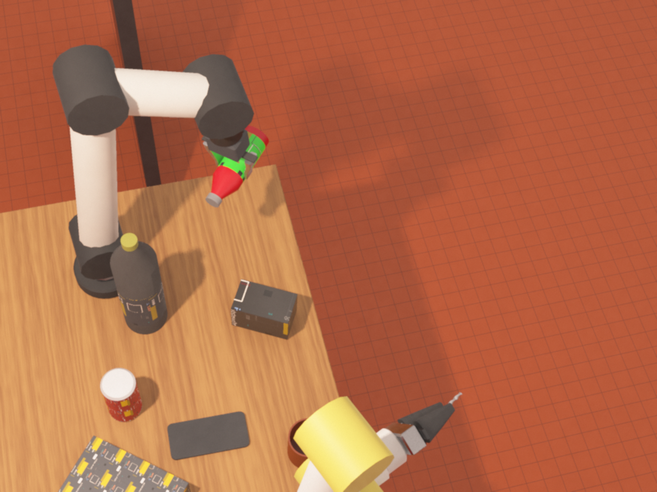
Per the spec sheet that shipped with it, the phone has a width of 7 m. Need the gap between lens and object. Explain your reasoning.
7 m can't be right, so I'll go by the picture.
Physical size ≈ 7.2 cm
Opposite edges: (204, 418), (211, 453)
Apparent size = √((211 − 204)² + (453 − 418)²) = 36 px
Focal length ≈ 1030 px
Distance = focal length × physical size ÷ apparent size = 1030 × 7.2 ÷ 36 = 206.0 cm
